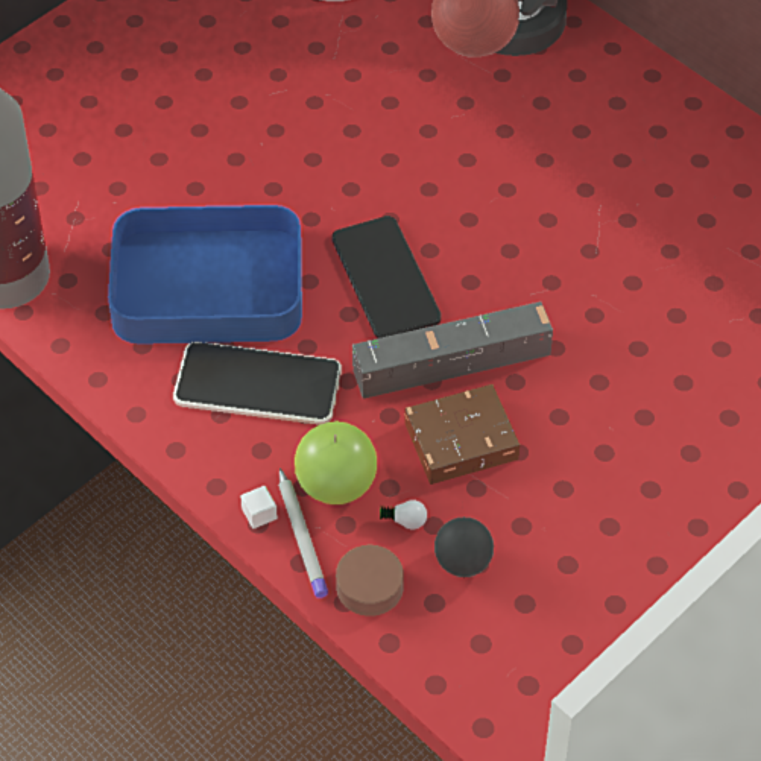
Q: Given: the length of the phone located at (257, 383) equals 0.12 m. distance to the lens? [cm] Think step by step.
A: Physical size = 12.0 cm (as stated)
Edges: (179, 372), (336, 393)
Apparent size = √((336 − 179)² + (393 − 372)²) = 158 px
Focal length ≈ 2270 px
Depth = focal length × physical size ÷ apparent size = 2270 × 12.0 ÷ 158 = 172.4 cm
